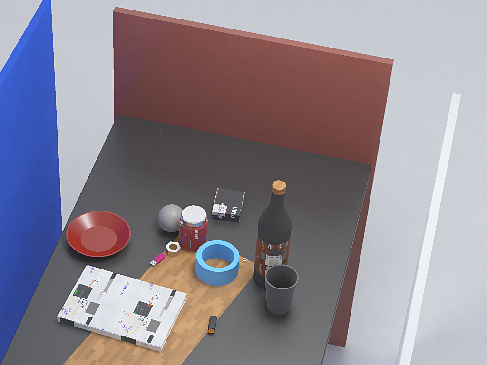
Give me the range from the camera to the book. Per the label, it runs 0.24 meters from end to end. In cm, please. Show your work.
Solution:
Actual size ≈ 24.0 cm (given)
Edge pixels: (71, 292), (174, 322)
Apparent size = sqrt((174 - 71)^2 + (322 - 292)^2) = 107 px
Focal length ≈ 1370 px
Depth = focal length * actual size / apparent size = 1370 * 24.0 / 107 = 307.3 cm
